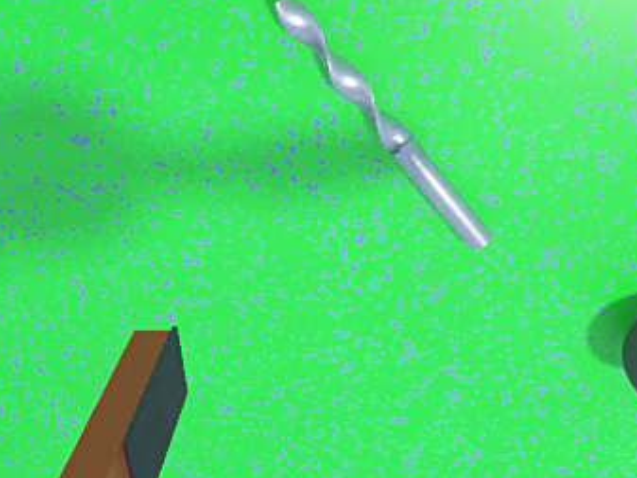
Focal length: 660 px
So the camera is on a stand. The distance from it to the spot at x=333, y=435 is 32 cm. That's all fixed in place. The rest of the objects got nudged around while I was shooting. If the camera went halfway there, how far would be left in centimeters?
16
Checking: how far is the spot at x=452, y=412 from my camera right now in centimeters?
30.8
